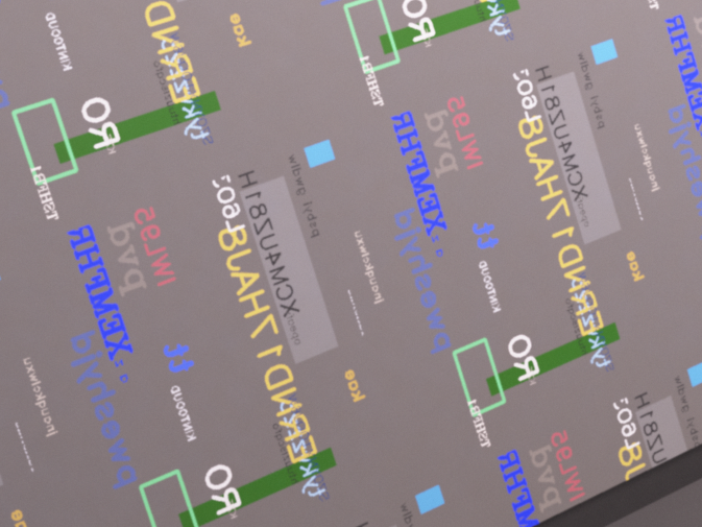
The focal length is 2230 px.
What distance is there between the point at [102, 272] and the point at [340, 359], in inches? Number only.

2.7

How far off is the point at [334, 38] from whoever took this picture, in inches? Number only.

23

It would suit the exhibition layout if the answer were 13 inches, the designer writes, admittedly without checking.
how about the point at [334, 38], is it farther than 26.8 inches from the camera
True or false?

false

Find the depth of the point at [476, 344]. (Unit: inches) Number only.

23.6

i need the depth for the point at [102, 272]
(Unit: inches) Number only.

21.6

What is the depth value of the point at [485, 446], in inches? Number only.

23.6

